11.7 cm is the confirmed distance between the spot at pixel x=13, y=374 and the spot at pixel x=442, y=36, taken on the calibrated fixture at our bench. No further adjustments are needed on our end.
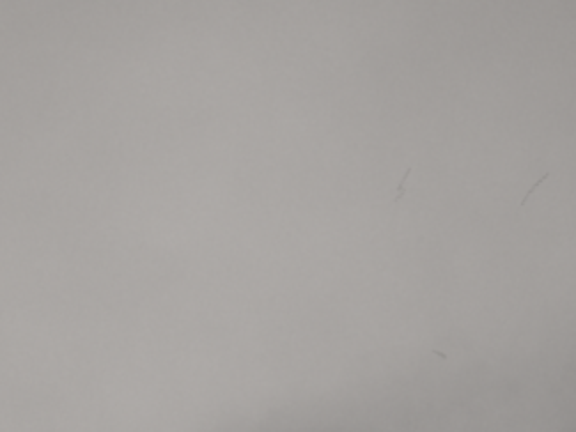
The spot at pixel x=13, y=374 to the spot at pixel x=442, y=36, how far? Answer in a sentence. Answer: From the spot at pixel x=13, y=374 to the spot at pixel x=442, y=36 it is 11.7 cm.
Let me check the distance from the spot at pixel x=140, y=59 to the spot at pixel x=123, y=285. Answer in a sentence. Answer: The spot at pixel x=140, y=59 and the spot at pixel x=123, y=285 are 4.6 cm apart.
